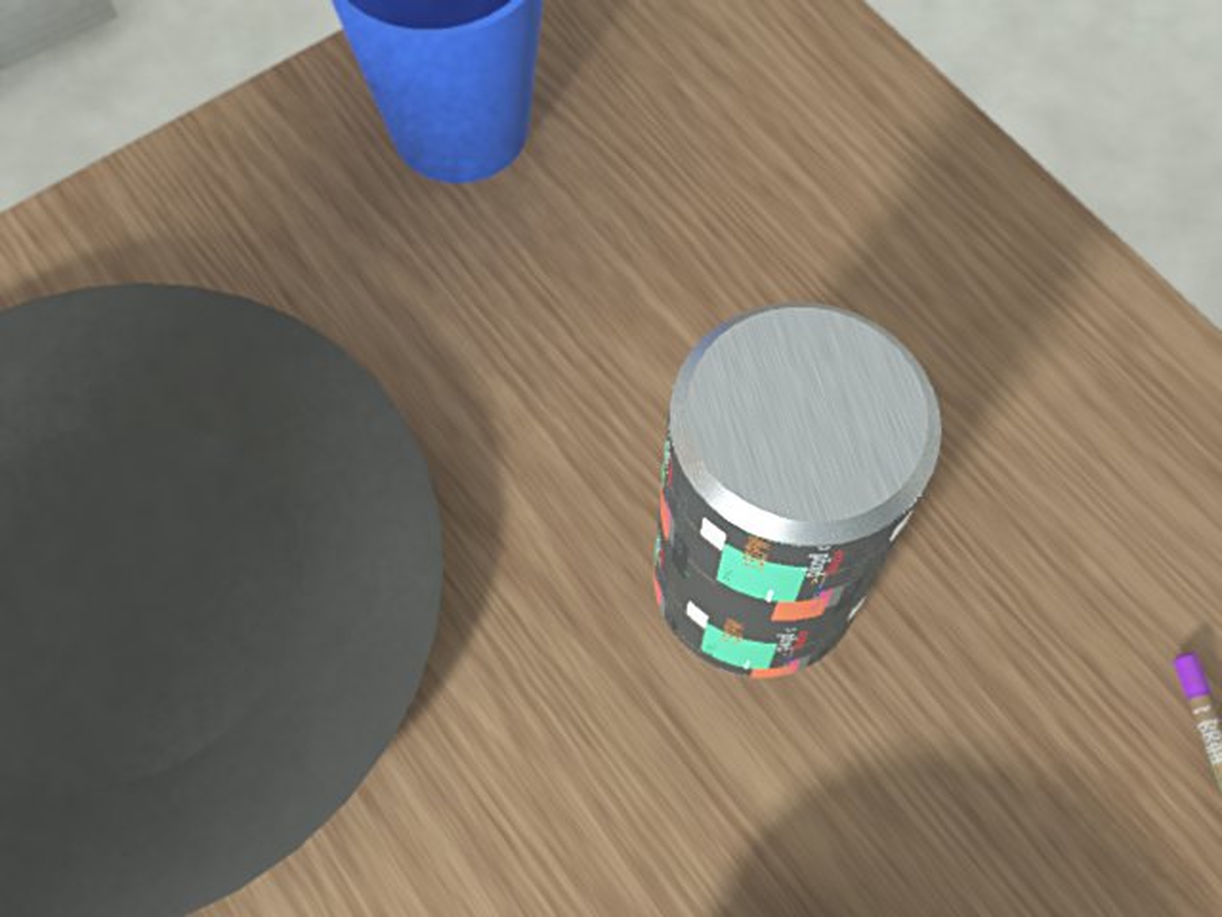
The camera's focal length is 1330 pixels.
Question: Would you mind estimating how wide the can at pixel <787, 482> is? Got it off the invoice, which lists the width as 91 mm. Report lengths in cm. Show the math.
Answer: Actual size ≈ 9.1 cm (given)
There's nothing to calculate: the width is 9.1 cm.
